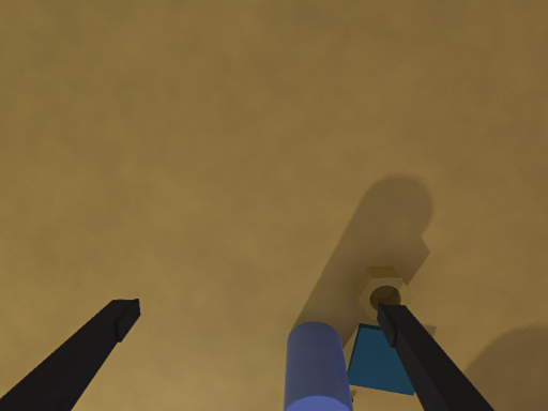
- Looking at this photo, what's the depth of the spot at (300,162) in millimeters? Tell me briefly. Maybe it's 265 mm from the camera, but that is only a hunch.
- 223 mm.
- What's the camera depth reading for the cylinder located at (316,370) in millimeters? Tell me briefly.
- Around 207 mm.
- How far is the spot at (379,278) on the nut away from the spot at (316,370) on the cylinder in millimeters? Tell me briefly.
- ~71 mm
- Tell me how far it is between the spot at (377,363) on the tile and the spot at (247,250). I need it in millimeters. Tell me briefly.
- Around 131 mm.
